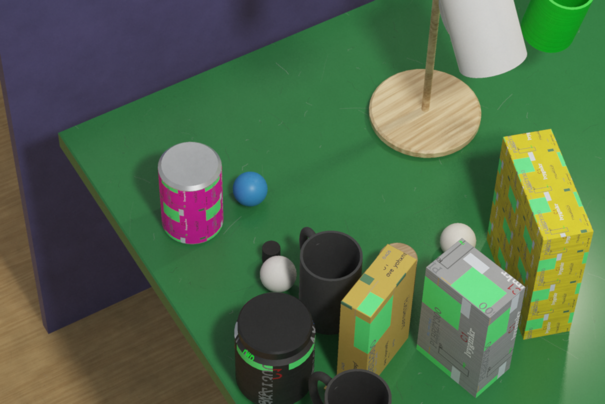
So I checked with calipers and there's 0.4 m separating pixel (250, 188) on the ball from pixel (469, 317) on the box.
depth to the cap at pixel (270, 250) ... 2.33 m
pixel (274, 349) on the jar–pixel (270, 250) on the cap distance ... 0.24 m
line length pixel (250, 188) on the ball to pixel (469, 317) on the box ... 0.4 m
